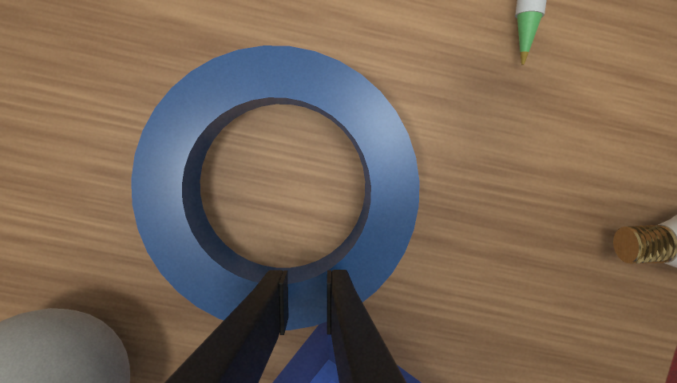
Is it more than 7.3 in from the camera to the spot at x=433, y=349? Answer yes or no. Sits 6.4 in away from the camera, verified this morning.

no

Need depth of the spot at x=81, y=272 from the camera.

That's 6.1 in.

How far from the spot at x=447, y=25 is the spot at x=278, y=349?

5.5 in

